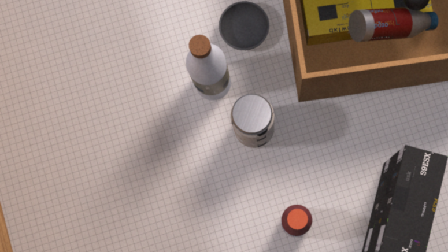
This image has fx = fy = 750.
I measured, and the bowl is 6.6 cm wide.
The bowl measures 6.6 cm across.
